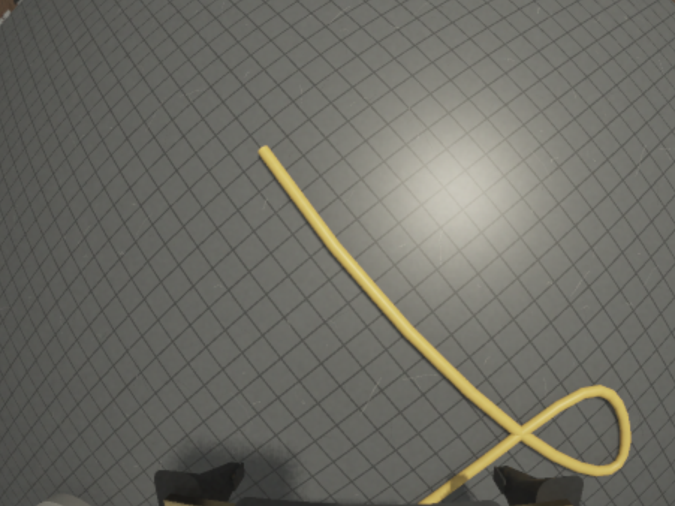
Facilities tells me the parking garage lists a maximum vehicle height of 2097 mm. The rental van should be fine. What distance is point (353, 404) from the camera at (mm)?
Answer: 208 mm
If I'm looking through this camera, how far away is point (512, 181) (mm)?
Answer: 209 mm
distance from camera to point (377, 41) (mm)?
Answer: 227 mm
